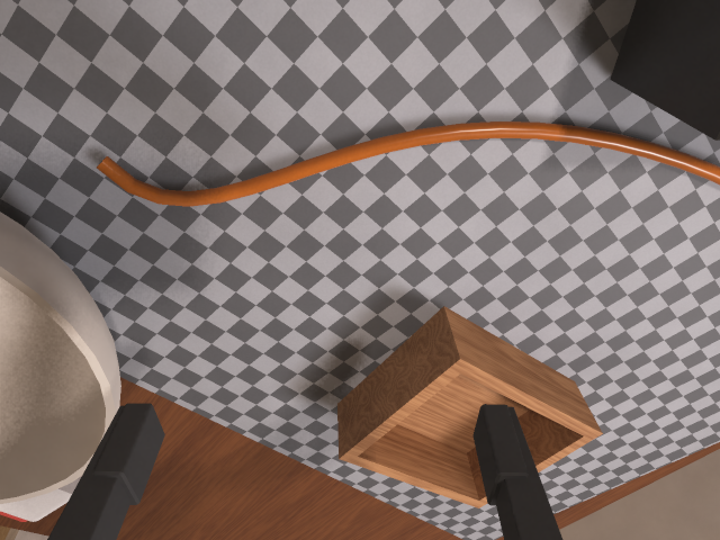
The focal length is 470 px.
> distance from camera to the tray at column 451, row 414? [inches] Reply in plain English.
Approximately 9.7in.
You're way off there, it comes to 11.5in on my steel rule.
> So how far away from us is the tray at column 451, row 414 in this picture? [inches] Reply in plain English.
Based on your figure, 11.5in.
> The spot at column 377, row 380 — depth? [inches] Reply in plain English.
That's 10.2in.
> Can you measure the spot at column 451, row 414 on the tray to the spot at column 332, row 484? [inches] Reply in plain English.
It comes to 4.4in.
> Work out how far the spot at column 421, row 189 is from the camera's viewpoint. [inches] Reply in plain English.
The camera is 7.9in from the spot at column 421, row 189.
